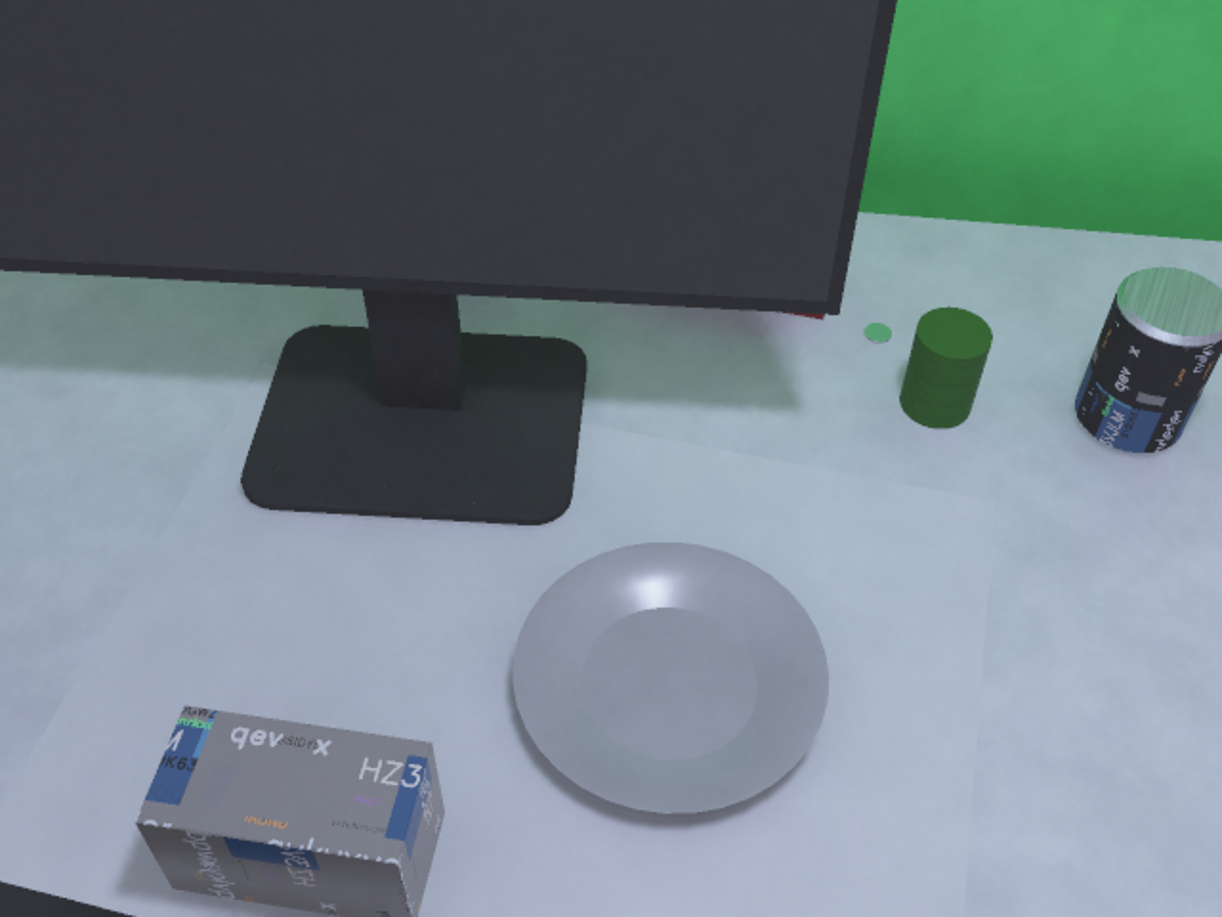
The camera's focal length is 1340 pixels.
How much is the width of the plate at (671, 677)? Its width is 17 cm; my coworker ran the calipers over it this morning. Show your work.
True size = 17.0 cm (as stated)
No estimate is needed, so the answer is 17.0 cm.
